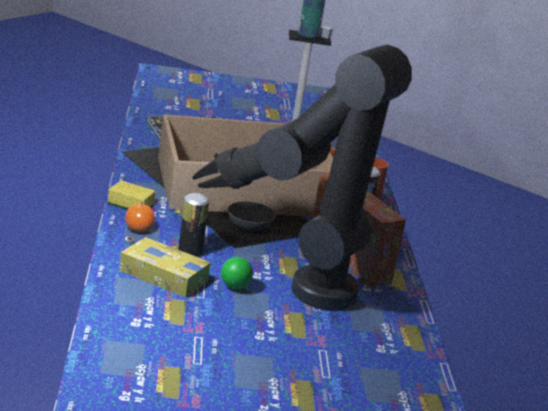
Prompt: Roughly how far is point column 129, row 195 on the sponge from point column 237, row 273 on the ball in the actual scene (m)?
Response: 0.41 meters.

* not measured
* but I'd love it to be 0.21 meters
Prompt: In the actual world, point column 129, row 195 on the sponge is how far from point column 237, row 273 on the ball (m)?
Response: 0.41 meters.

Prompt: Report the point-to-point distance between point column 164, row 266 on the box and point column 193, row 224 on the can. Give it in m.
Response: 0.14 meters.

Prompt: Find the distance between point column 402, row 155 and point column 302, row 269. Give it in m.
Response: 3.37 meters.

